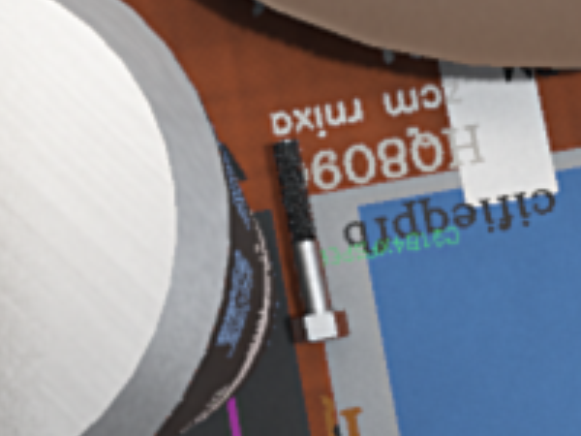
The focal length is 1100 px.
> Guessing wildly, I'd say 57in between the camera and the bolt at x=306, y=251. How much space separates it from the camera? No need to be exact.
The bolt at x=306, y=251 has a depth from the camera of 8in.
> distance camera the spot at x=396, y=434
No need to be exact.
The spot at x=396, y=434 is at a depth of 9in.
